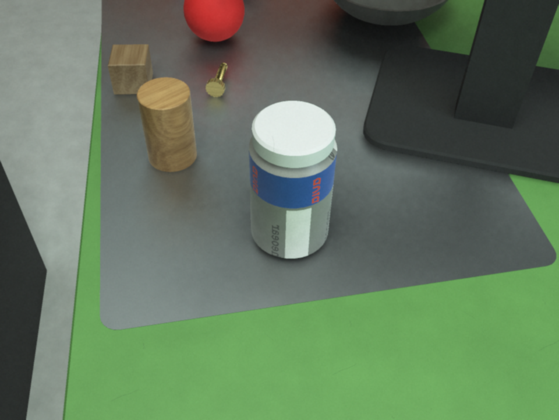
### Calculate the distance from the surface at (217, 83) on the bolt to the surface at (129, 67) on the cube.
3.4 in or so.

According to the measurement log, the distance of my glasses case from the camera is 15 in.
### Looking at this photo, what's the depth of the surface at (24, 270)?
55.3 in.

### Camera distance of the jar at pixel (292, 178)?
Its depth is about 16.9 in.

